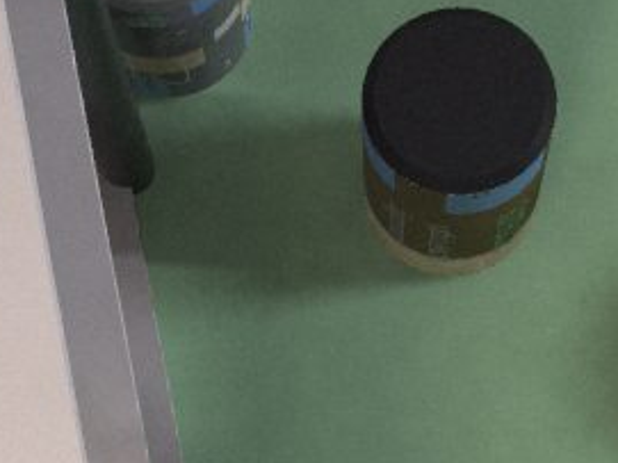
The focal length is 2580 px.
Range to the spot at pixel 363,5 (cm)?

100.6 cm.

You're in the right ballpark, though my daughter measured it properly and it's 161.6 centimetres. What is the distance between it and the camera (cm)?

161.6 cm.

